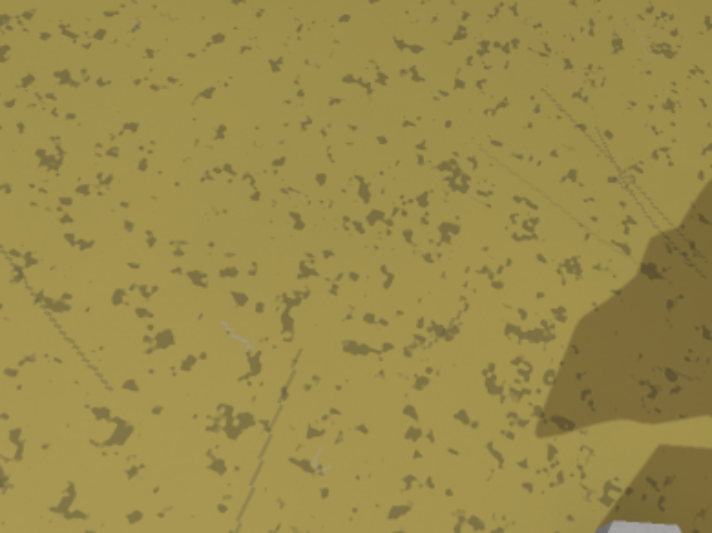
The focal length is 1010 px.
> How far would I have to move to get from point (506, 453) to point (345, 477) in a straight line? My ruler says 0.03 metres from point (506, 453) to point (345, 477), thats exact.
0.03 metres
